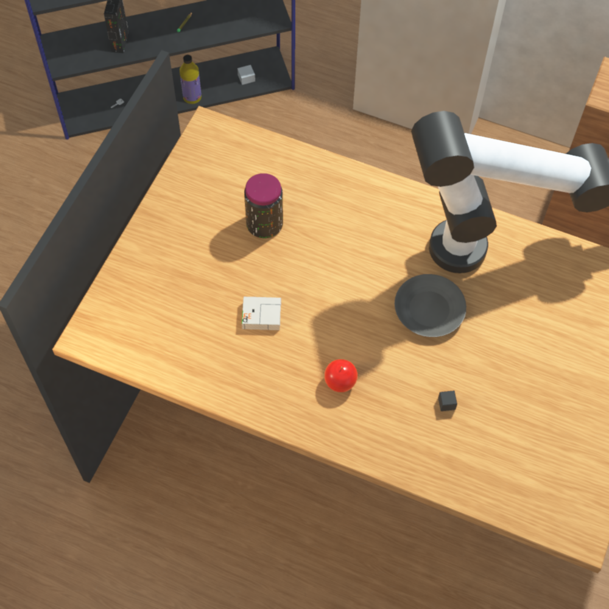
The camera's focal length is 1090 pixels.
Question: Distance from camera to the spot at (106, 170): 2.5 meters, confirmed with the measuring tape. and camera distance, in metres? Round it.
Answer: 2.5 meters

